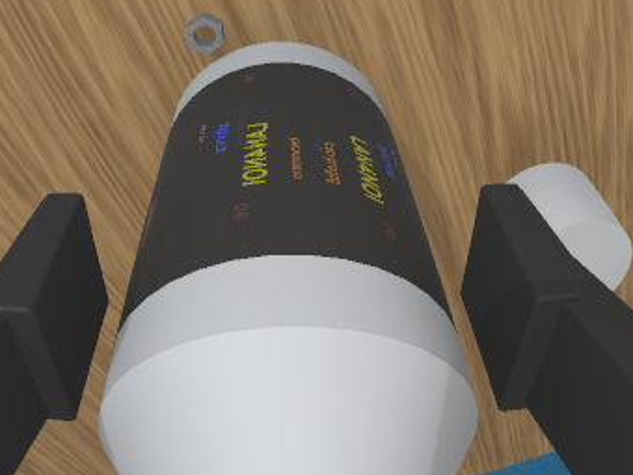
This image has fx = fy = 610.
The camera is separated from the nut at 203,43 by 0.16 m.
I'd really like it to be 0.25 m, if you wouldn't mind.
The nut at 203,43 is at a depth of 0.16 m.
